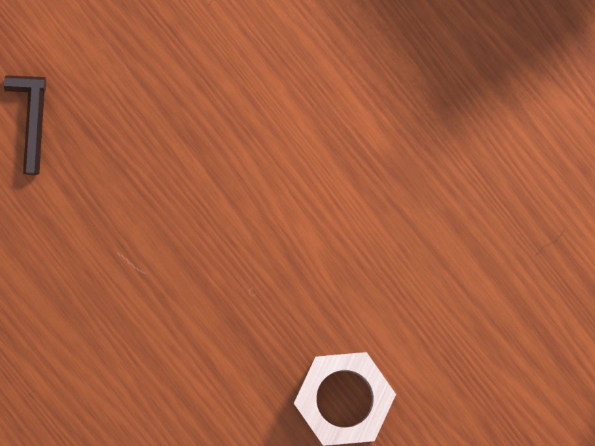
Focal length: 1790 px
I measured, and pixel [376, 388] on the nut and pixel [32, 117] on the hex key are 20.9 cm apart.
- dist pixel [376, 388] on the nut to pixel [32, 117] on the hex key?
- 20.9 cm
